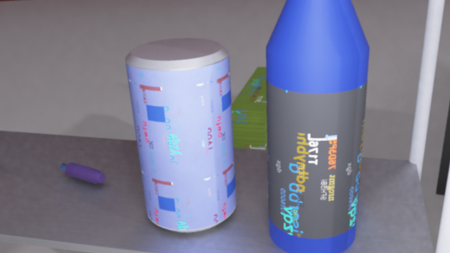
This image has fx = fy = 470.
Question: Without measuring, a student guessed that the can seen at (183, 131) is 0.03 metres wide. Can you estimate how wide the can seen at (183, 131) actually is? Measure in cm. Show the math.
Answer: Distance ~ 31.2 cm
Opposite edges: (137, 139), (232, 130)
Size in pixels = sqrt((232 - 137)**2 + (139 - 130)**2) = 95 px
Physical size = distance * size in pixels / focal length = 31.2 * 95 / 470 = 6.3 cm
